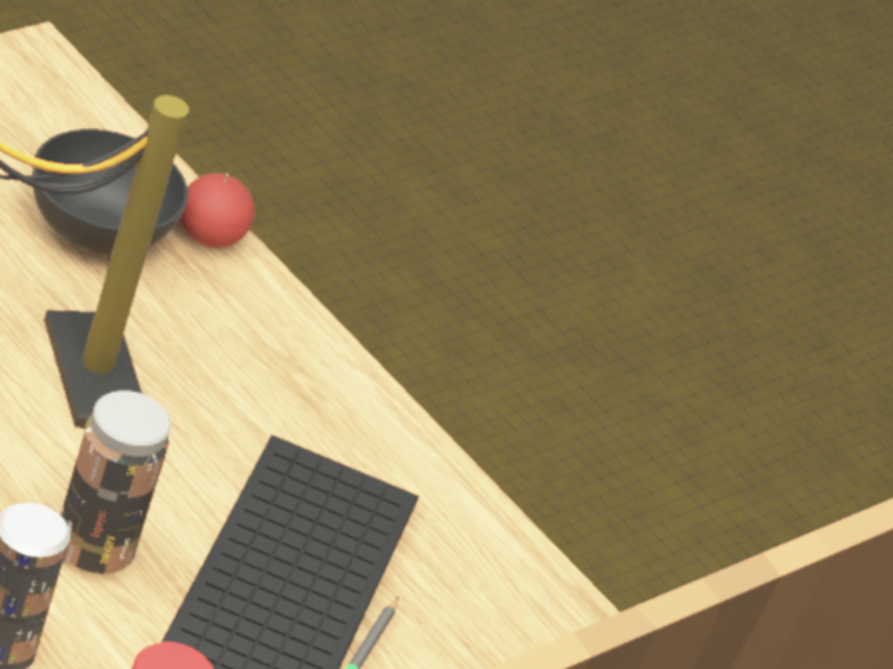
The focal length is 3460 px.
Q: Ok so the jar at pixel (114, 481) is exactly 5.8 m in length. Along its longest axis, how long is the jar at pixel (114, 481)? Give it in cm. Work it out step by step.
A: 5.8 m can't be right, so I'll go by the picture.
Depth ≈ 259.7 cm
Endpoints: (86, 569), (140, 393)
Size in pixels = √((140 − 86)² + (569 − 393)²) = 184 px
Actual size = depth × size in pixels ÷ focal length = 259.7 × 184 ÷ 3460 = 13.8 cm
